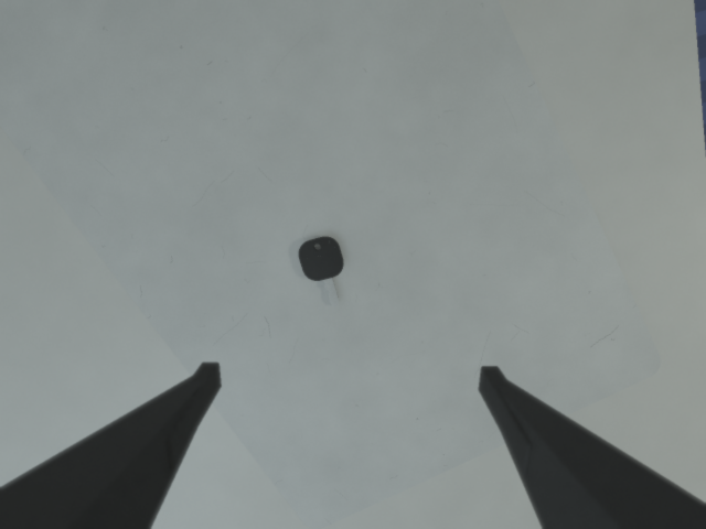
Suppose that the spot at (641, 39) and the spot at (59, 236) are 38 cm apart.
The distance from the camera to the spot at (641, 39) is 22 cm.
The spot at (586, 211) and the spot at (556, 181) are 3 cm apart.
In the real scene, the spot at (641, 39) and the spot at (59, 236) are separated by 38 cm, point to point.
